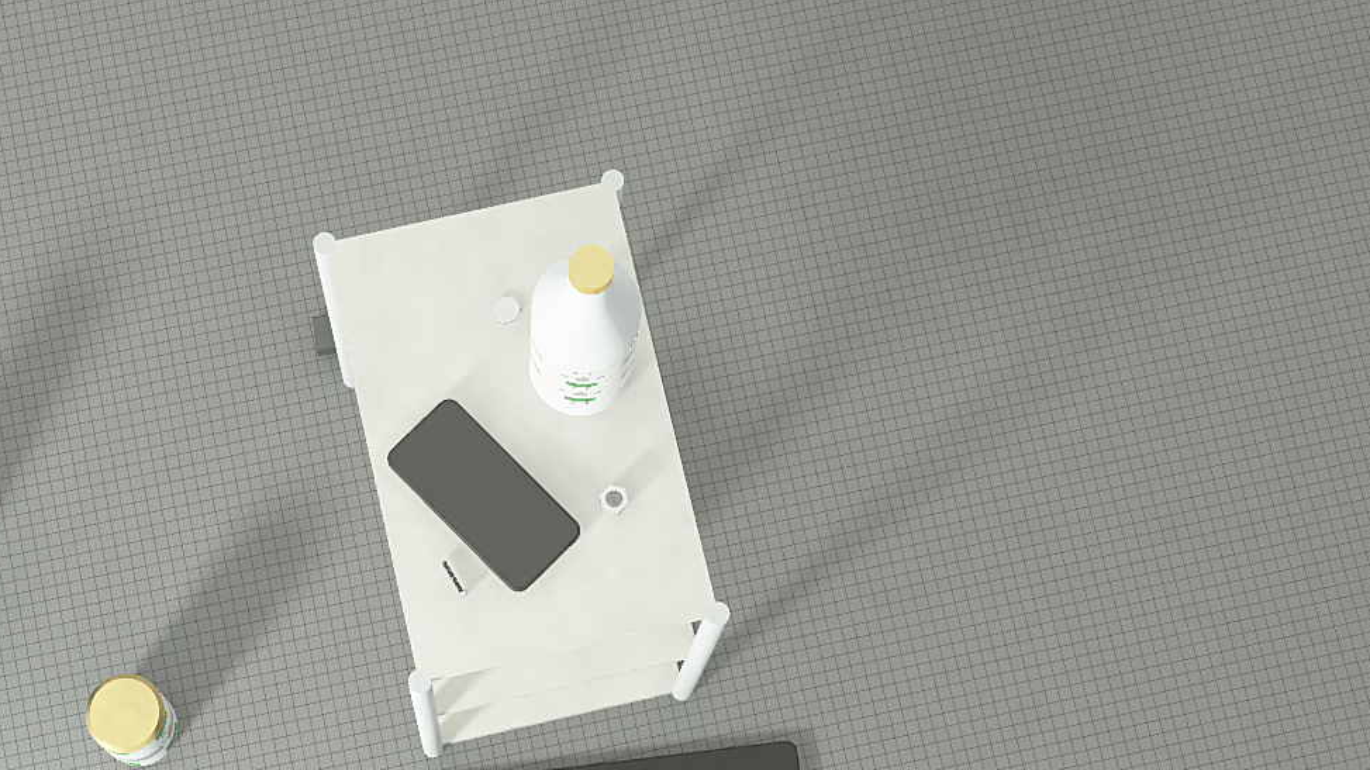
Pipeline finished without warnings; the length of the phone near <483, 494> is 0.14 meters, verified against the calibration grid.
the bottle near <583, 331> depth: 2.13 meters
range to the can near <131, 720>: 2.62 meters
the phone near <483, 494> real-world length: 0.14 meters
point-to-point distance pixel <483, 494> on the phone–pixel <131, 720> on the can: 0.48 meters
